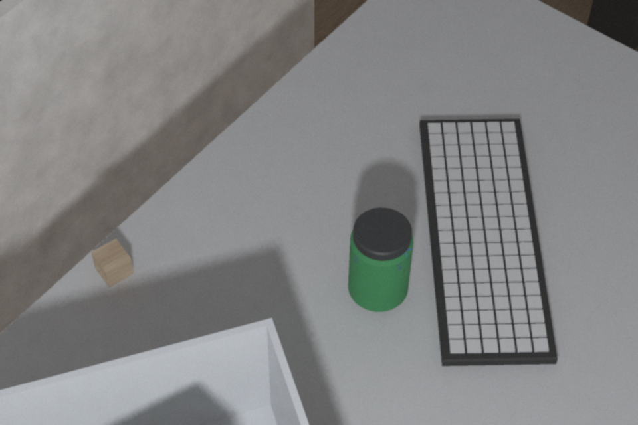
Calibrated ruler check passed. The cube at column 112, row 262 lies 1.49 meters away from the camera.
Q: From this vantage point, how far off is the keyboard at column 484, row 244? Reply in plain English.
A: That's 1.53 meters.
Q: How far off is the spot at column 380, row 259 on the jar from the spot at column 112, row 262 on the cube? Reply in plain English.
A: Straight line: 0.32 meters.
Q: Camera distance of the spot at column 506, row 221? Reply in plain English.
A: 1.55 meters.
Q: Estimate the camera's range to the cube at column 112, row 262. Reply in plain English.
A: I'll go with the given 1.49 meters.
